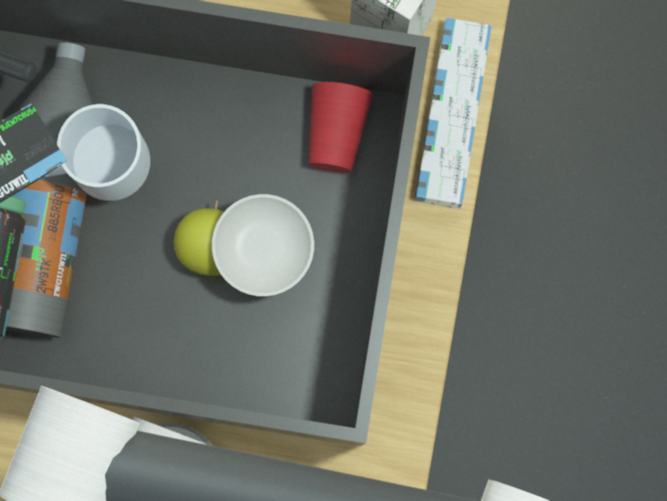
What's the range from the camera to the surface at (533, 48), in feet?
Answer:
About 9.3 ft.
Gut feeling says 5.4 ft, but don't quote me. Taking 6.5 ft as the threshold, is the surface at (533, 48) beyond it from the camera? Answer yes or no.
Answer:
Yes.
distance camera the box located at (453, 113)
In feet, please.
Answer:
About 6.1 ft.
